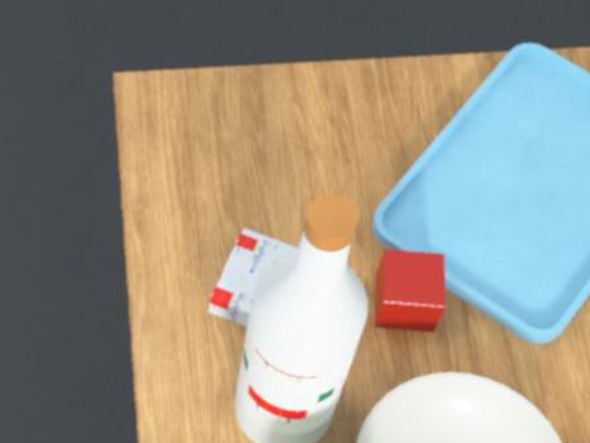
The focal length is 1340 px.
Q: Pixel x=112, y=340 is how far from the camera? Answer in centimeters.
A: 208.4 centimetres
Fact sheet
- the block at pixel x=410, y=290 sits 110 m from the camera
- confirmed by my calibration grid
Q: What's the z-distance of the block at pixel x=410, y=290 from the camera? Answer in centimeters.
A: I think there's been a mix-up: it looks like 106.7 centimetres, not 110 m.
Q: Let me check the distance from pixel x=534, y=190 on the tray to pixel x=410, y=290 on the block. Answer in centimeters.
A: 17.7 centimetres
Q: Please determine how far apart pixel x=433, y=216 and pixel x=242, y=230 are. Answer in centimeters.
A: 16.7 centimetres
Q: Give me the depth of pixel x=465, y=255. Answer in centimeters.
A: 113.9 centimetres
